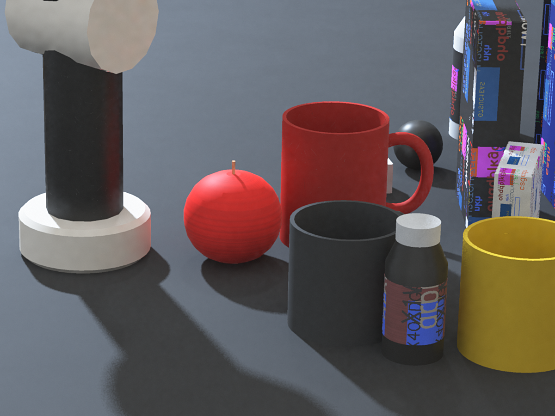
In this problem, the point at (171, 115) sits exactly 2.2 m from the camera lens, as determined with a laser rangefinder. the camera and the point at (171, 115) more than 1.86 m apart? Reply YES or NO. YES
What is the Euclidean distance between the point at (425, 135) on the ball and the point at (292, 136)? Approximately 0.26 m
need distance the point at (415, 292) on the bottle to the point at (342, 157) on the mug Approximately 0.24 m
